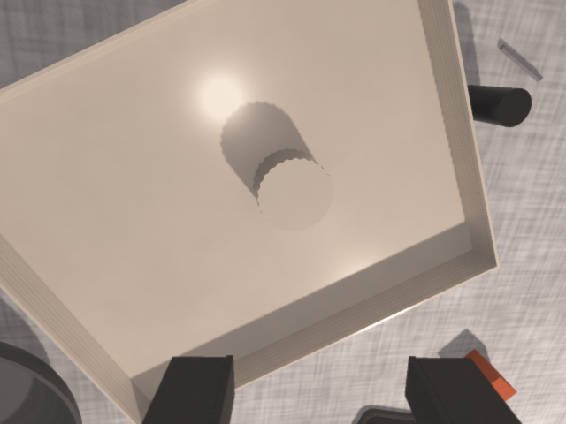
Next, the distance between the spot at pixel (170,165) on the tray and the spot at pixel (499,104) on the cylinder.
Around 7.8 inches, point to point.
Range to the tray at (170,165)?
It's 8.7 inches away.
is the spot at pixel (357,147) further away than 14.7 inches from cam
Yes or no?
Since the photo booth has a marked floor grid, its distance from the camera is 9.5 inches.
No.
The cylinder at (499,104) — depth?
Depth: 8.1 inches.
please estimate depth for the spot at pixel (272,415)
The depth is 12.9 inches.
